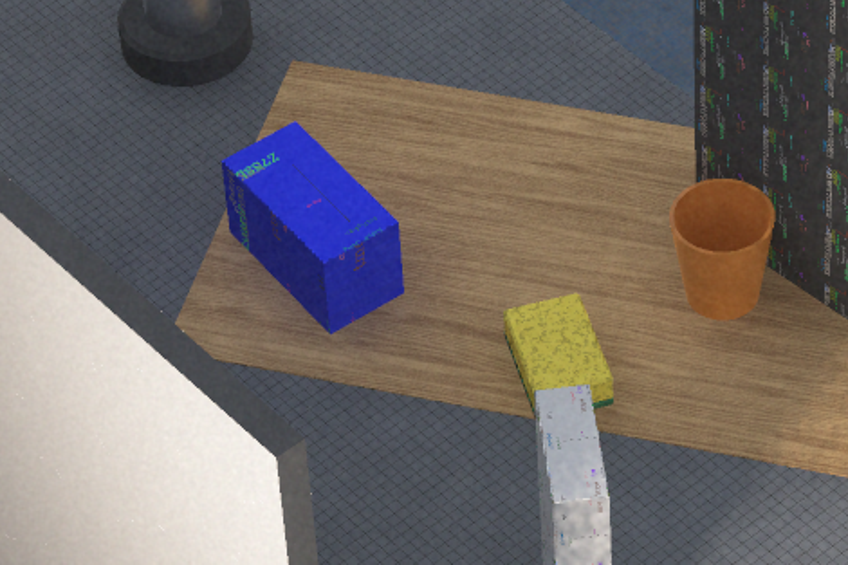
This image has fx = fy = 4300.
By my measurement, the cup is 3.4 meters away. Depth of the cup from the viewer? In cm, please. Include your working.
Distance from the camera = 340.0 cm (given)
No estimate is needed, so the answer is 340.0 cm.
